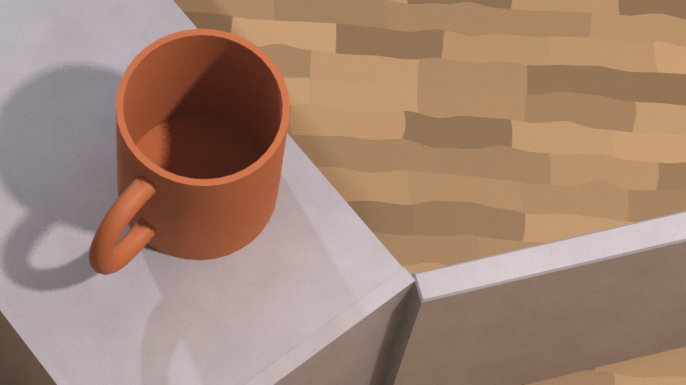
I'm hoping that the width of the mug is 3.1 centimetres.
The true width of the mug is 7.1 centimetres.
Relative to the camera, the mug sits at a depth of 99.6 centimetres.
